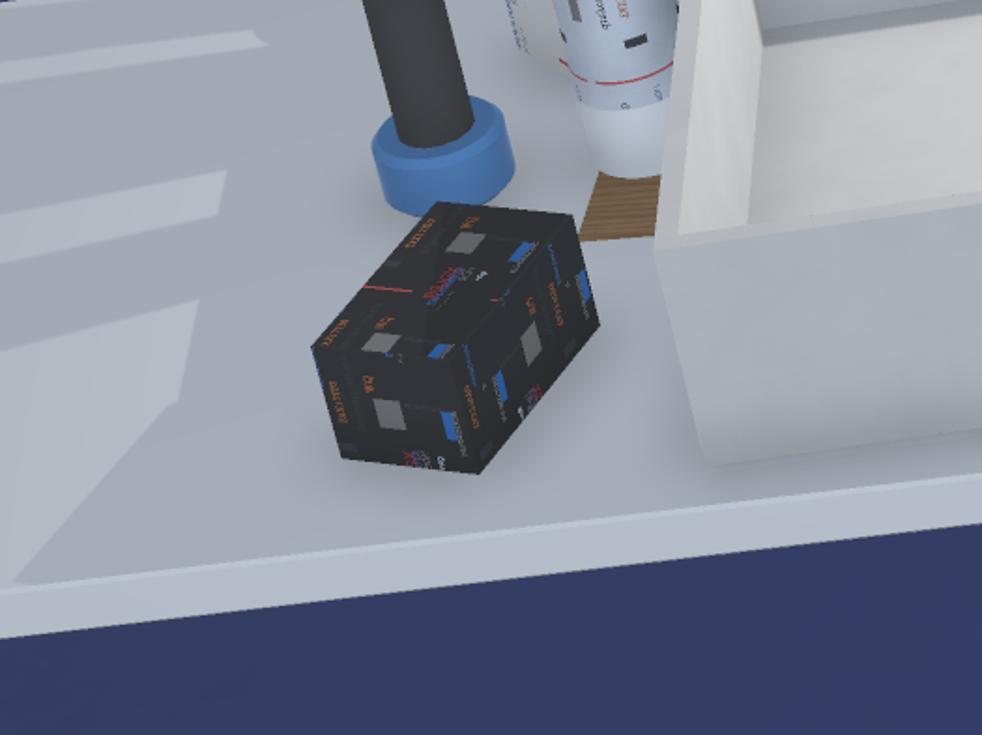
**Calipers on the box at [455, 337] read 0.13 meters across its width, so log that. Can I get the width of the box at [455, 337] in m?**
0.13 meters

